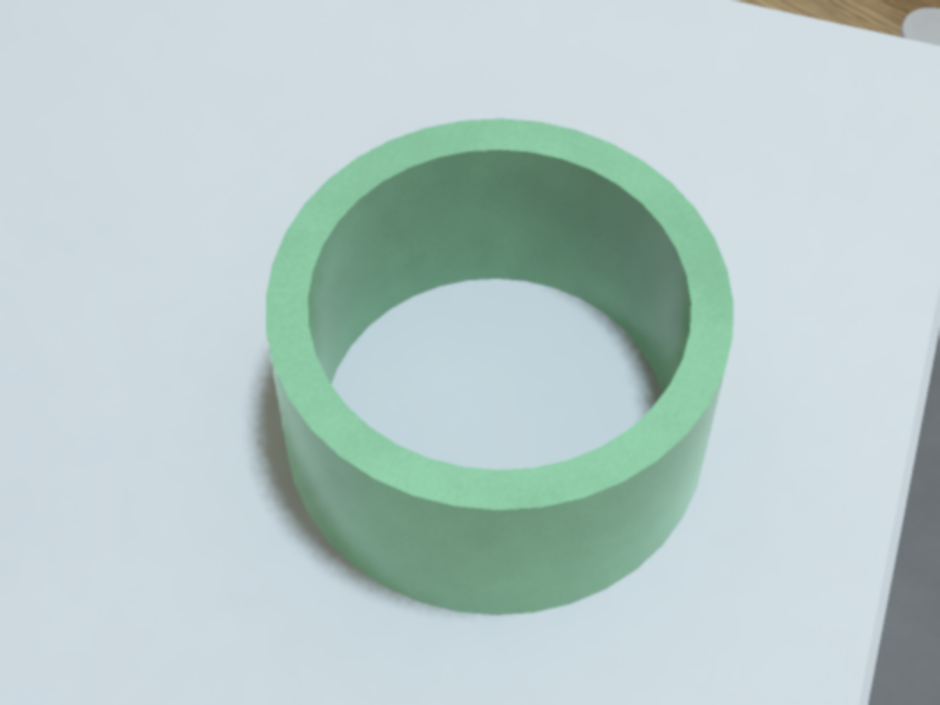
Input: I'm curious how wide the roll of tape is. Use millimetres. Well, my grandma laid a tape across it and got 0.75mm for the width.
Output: I think there's been a mix-up: it looks like 90mm, not 0.75mm.
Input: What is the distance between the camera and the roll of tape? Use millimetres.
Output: 398mm
